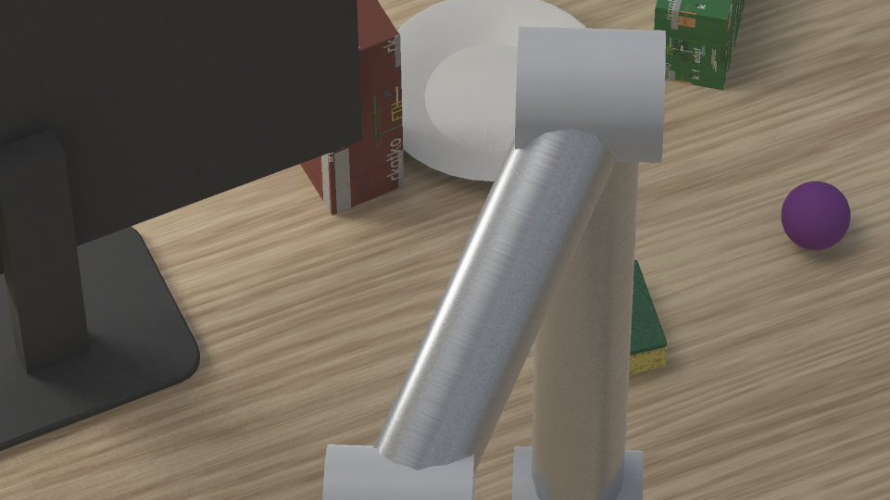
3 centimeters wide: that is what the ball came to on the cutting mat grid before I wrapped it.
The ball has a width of 3 centimeters.
